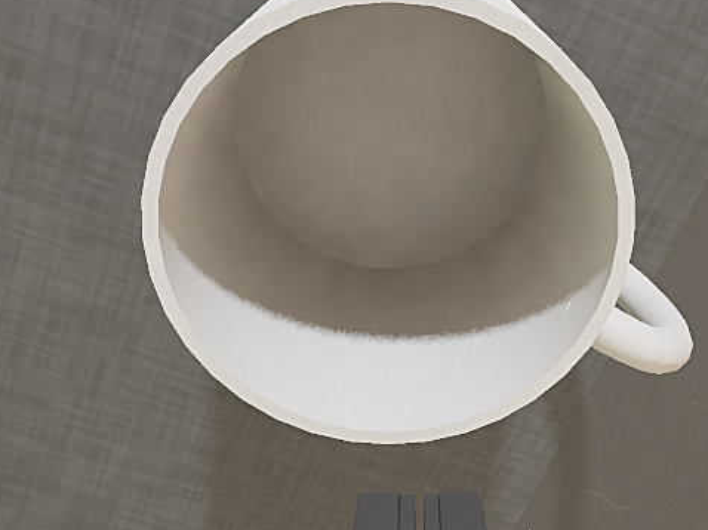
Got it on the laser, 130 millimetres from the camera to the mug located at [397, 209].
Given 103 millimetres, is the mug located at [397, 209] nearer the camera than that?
no
